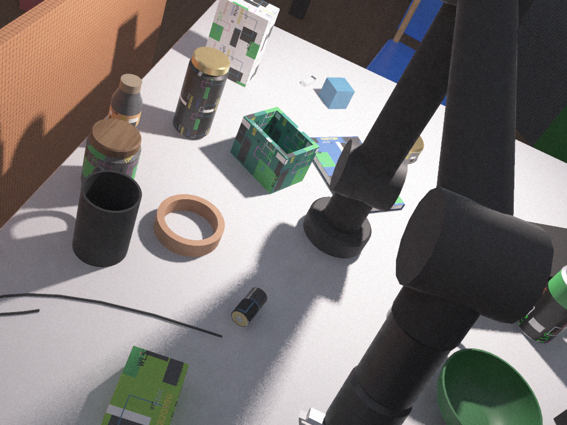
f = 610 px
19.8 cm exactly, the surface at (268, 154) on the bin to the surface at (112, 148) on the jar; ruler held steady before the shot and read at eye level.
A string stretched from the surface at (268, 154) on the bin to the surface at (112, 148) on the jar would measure 19.8 cm.
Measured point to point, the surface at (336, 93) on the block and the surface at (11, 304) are 56 cm apart.
